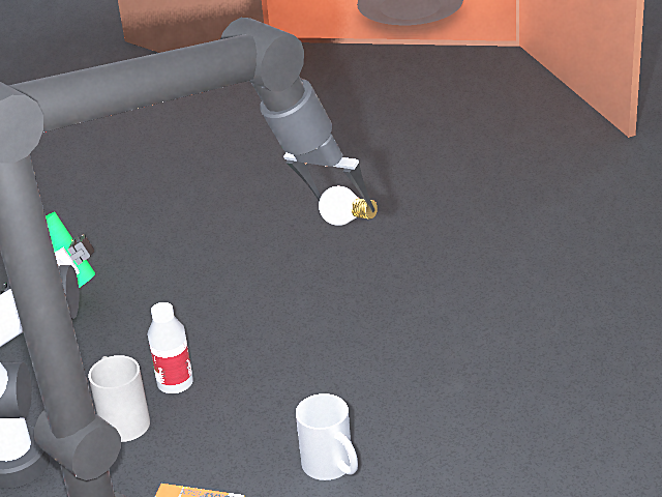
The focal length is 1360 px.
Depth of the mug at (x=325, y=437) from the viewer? 1.71 m.
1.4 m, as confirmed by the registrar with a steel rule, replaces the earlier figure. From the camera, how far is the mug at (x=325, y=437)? 1.4 m.
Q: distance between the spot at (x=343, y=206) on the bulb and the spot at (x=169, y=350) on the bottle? 0.26 m.
